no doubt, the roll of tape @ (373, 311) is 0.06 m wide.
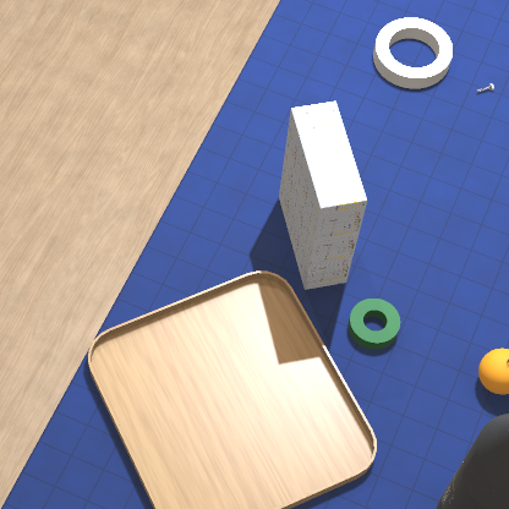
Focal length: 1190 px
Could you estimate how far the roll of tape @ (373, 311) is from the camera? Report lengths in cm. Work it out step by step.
Real span = 6.0 cm (from the question)
Edge pixels: (349, 323), (399, 323)
Apparent span = 399 - 349 = 50 px
Distance = focal length · real span / apparent span = 1190 · 6.0 / 50 = 142.8 cm
